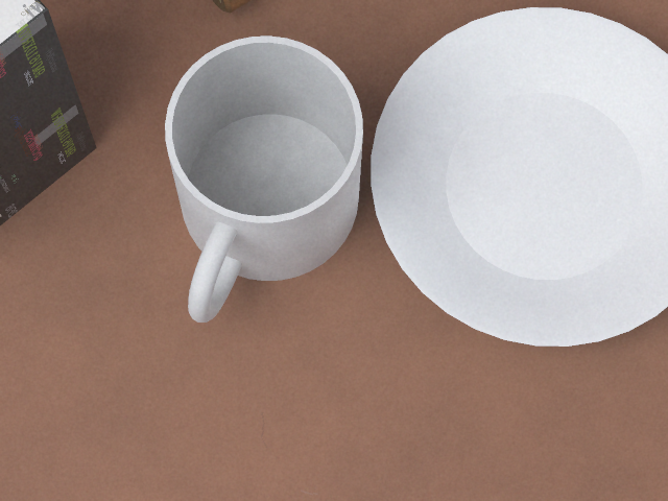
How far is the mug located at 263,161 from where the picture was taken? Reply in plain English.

89 cm or so.

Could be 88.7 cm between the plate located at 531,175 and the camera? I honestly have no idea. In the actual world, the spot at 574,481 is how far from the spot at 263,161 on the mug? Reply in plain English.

Close to 20.6 cm.

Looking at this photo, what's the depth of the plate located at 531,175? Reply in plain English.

88.9 cm or so.

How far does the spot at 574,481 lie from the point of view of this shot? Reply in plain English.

It's 85.4 cm away.

